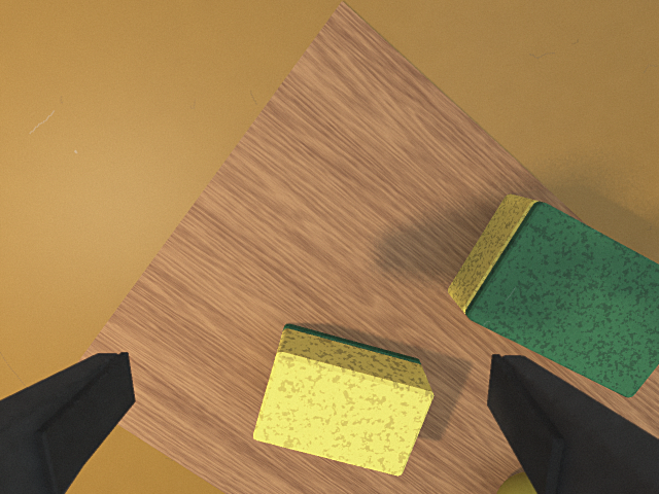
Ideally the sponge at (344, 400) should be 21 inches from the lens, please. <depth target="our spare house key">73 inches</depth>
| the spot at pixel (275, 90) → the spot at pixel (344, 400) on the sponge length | 7 inches |
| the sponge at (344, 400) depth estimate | 8 inches |
